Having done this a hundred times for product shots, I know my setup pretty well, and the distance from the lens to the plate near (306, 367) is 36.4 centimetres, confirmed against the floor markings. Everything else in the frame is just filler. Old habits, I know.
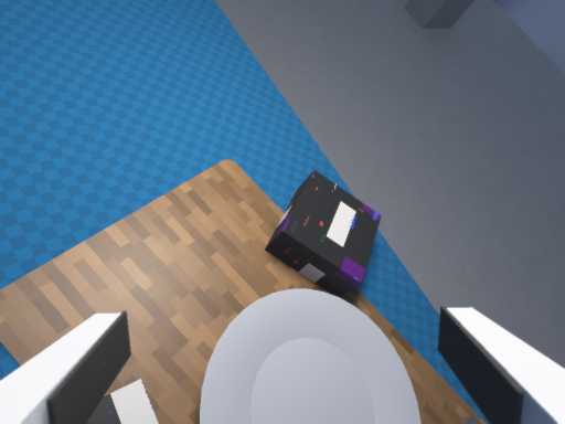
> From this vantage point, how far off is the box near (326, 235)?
~40.2 centimetres.
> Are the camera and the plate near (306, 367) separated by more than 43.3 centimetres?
No.
